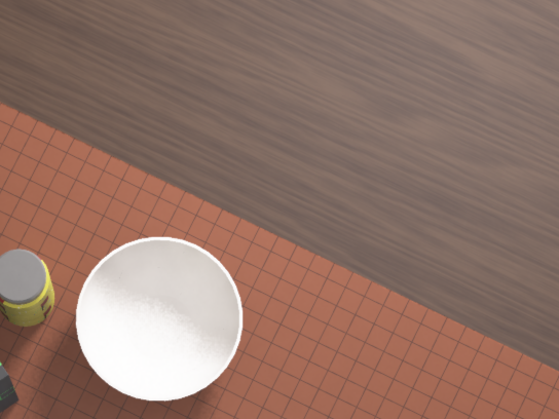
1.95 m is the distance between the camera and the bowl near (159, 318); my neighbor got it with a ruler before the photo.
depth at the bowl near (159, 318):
1.95 m
